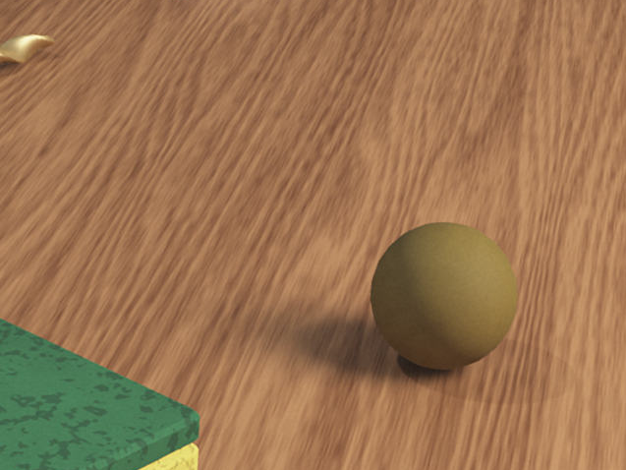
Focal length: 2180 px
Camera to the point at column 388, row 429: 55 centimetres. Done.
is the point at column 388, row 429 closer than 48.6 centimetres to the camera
no
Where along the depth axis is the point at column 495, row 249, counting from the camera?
57.1 centimetres
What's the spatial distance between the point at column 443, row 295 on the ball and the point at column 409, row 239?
2 centimetres
